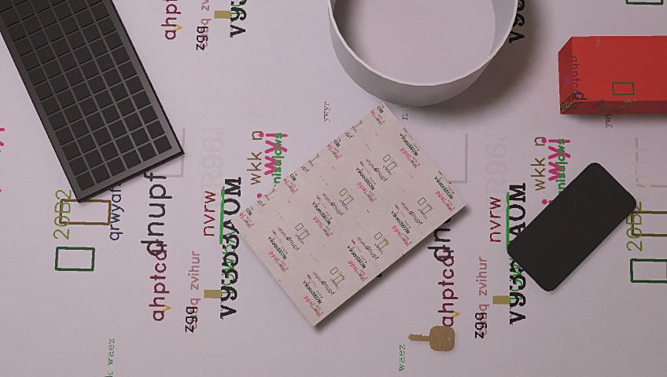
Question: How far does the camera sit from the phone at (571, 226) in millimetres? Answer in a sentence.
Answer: The z-distance from the camera to the phone at (571, 226) is 1137 millimetres.

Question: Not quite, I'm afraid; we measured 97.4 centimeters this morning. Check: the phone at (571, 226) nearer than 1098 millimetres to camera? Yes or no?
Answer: yes

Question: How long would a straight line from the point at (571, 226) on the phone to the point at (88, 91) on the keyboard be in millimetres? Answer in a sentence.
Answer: The direct distance between the point at (571, 226) on the phone and the point at (88, 91) on the keyboard works out to 482 millimetres.

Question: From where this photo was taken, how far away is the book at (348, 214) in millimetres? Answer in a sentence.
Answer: The distance from the camera to the book at (348, 214) is 962 millimetres.

